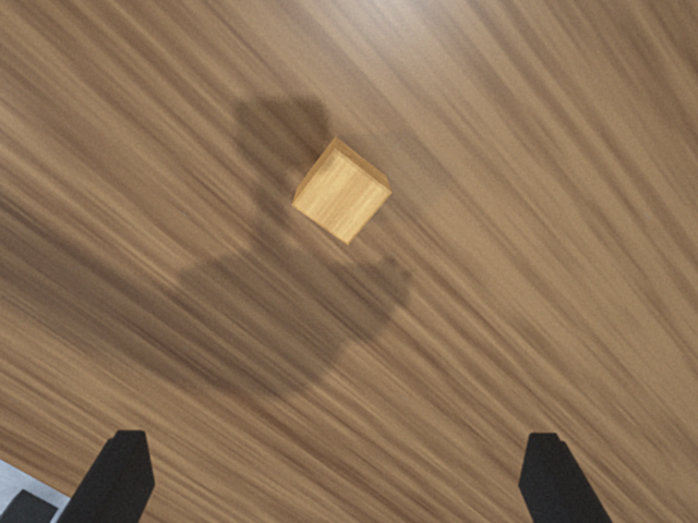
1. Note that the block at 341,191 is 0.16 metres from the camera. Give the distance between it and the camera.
It's 0.16 metres.
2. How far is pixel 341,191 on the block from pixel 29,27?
Straight line: 0.12 metres.
